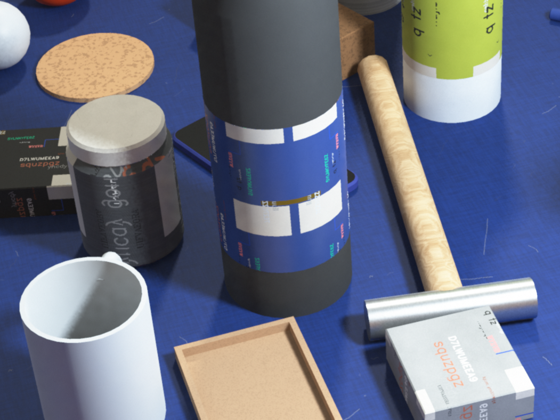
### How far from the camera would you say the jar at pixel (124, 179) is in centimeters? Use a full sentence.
The z-distance from the camera to the jar at pixel (124, 179) is 105.9 centimeters.

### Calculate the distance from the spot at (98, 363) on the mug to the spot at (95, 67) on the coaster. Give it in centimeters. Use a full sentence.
Measured in 3D, the distance from the spot at (98, 363) on the mug to the spot at (95, 67) on the coaster is 44.1 centimeters.

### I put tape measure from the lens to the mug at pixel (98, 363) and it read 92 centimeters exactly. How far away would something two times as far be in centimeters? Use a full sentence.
It works out to 184 centimeters.

